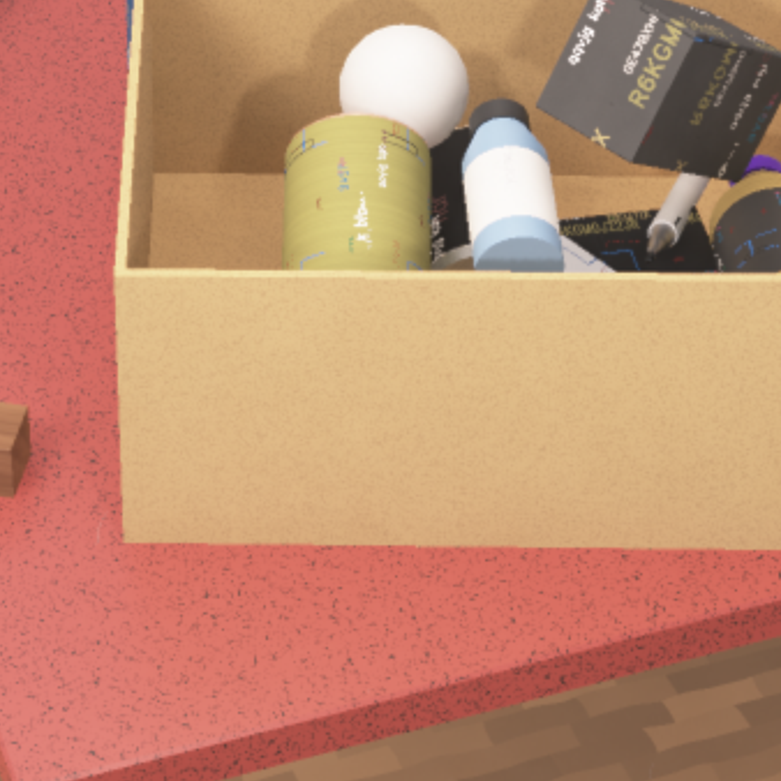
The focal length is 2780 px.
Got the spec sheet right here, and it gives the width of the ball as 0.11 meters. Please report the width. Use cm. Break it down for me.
Physical size ≈ 11.0 cm (as stated)
No estimate is needed, so the answer is 11.0 cm.
